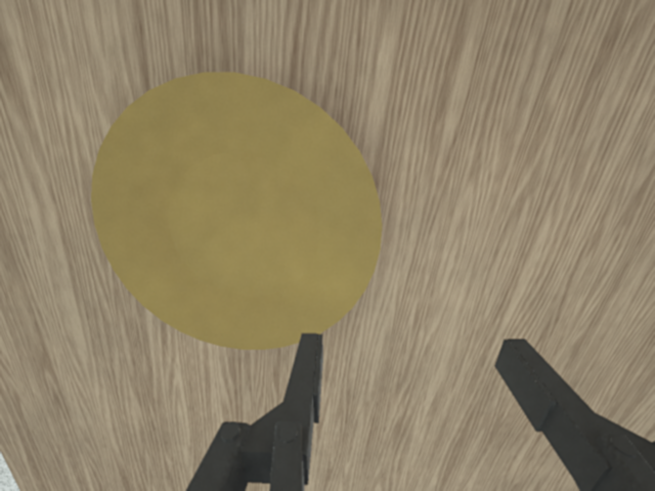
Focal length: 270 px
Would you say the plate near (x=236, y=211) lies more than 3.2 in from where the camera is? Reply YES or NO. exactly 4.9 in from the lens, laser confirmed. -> YES
